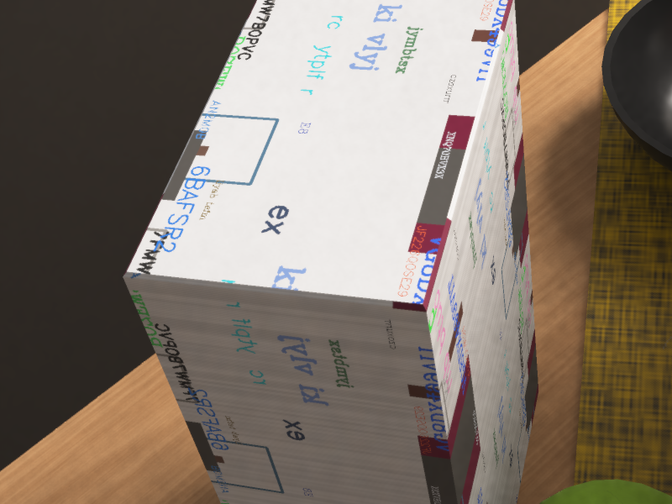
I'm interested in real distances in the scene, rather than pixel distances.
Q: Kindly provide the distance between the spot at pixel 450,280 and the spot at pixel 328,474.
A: About 2.5 inches.
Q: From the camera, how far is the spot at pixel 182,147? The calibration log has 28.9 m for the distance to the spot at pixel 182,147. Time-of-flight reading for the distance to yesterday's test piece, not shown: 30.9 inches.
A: About 28.9 inches, going by the photo. Is 28.9 m a typo?
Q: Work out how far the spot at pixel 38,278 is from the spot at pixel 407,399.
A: About 19.2 inches.
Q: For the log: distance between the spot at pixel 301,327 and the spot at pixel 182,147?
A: About 19.7 inches.
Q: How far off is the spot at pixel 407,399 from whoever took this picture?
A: About 10.1 inches.
